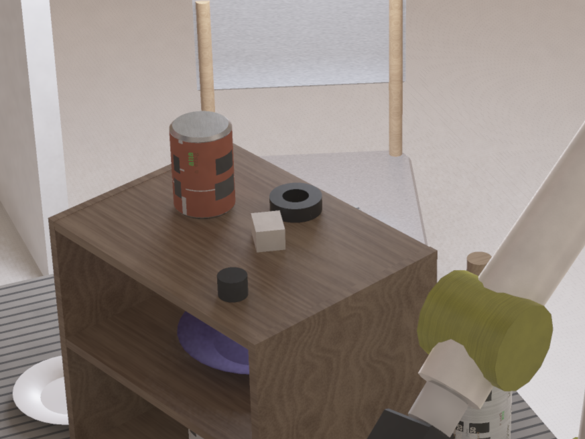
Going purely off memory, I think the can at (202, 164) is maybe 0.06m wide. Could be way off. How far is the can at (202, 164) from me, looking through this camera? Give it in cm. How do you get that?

Real size: about 7.2 cm
Opposite edges: (172, 166), (233, 163)
Apparent size = sqrt((233 - 172)^2 + (166 - 163)^2) = 61 px
Focal length: about 2110 px
Distance = focal length * real size / apparent size = 2110 * 7.2 / 61 = 249.0 cm
